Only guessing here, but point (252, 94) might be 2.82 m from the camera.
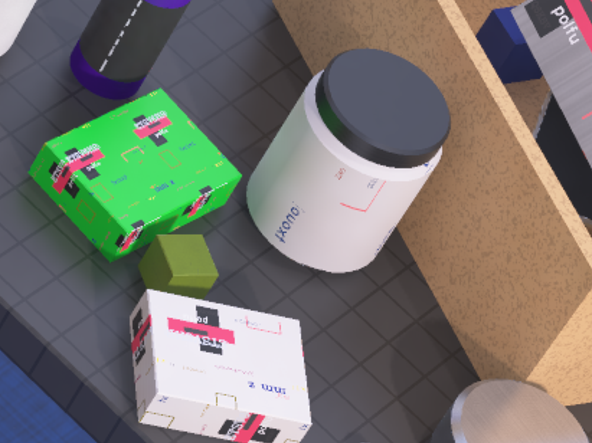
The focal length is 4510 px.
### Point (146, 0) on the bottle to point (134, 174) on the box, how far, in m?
0.1 m

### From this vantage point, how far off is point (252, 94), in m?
2.54 m

